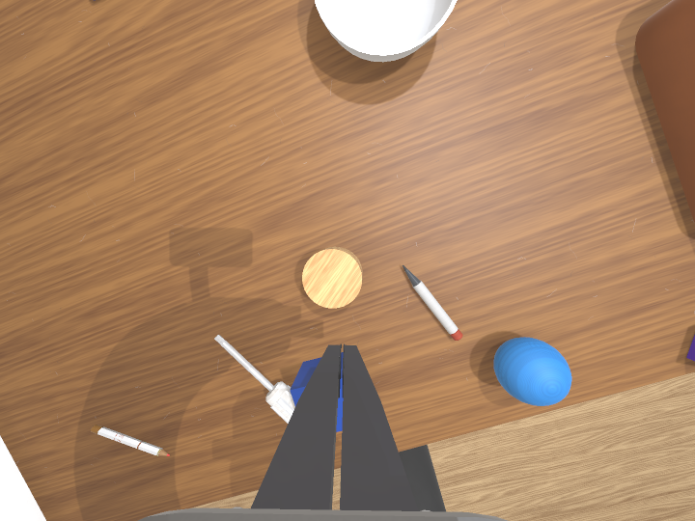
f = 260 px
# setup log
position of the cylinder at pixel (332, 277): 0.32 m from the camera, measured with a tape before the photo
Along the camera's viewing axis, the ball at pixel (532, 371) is 0.287 m out.
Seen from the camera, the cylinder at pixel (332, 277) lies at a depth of 0.32 m.
